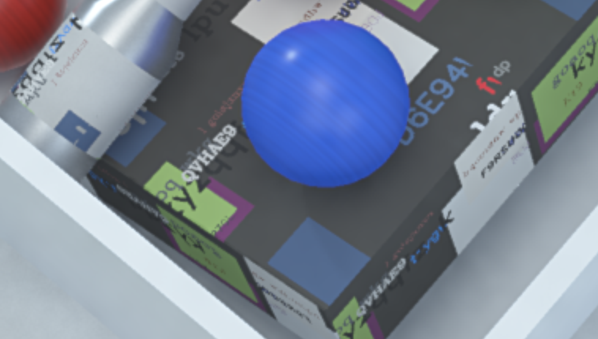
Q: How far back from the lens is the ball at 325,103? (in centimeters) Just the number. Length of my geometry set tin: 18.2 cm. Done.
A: 99.5
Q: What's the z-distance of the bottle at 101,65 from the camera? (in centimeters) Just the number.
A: 104.1
